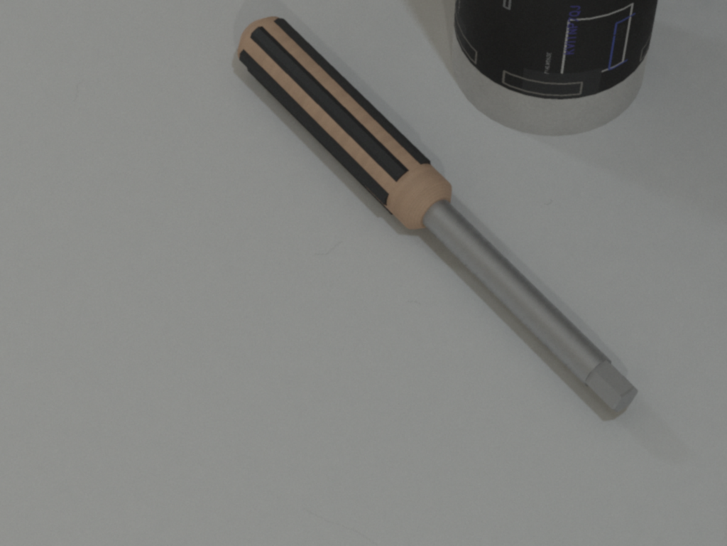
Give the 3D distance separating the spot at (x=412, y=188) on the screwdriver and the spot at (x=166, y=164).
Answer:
About 6.9 centimeters.
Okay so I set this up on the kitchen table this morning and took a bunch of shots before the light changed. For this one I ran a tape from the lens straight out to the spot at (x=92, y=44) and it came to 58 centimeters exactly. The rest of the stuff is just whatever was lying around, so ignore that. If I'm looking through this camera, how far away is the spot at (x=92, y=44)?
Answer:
58 centimeters.
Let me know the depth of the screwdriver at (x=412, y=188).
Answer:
About 53.2 centimeters.
